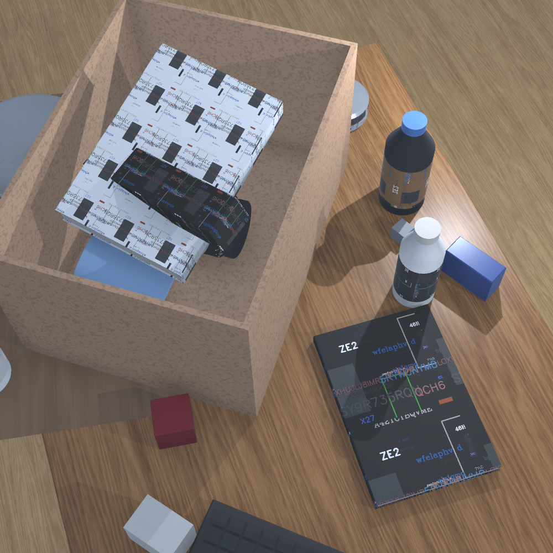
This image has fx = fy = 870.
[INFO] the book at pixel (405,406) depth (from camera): 101.3 centimetres
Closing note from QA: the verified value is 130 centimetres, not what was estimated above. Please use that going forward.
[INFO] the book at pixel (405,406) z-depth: 130 centimetres
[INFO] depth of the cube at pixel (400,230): 145.1 centimetres
